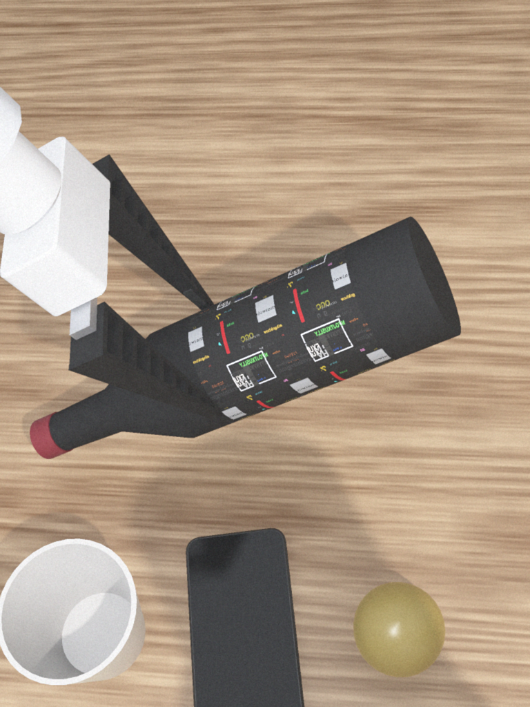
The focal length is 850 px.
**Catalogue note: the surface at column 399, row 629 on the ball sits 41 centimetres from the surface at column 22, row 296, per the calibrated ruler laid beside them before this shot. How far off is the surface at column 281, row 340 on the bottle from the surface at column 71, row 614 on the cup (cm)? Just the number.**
24.6

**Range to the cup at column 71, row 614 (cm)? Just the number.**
58.1

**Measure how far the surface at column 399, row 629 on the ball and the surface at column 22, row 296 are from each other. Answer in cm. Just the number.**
41

